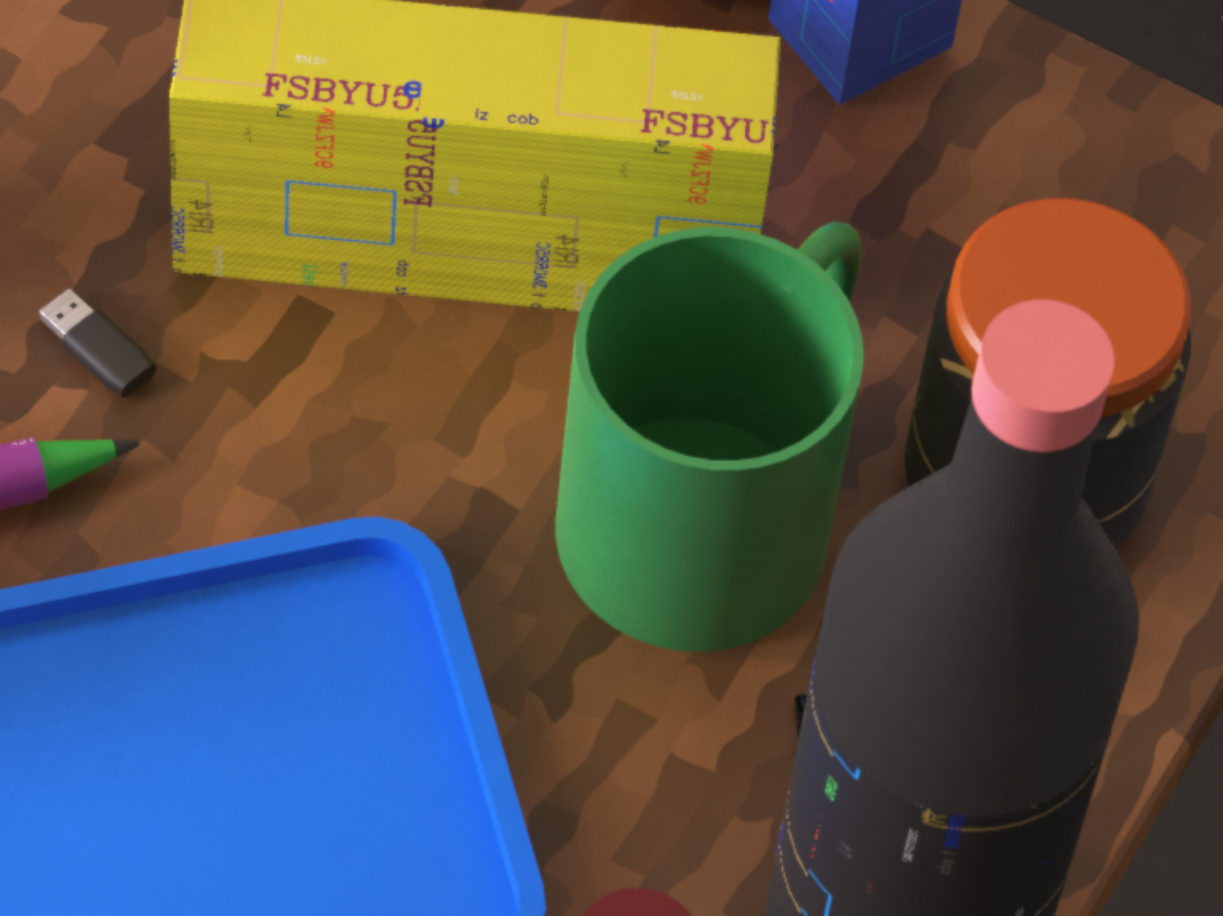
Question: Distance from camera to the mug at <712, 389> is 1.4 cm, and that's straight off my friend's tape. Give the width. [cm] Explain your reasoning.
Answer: 1.4 cm can't be right, so I'll go by the picture.
Distance from the camera ~ 135.0 cm
Edge pixels: (566, 416), (846, 445)
Span in the image = sqrt((846 - 566)**2 + (445 - 416)**2) = 281 px
Focal length ~ 4930 px
True span = distance from the camera * span in the image / focal length = 135.0 * 281 / 4930 = 7.7 cm
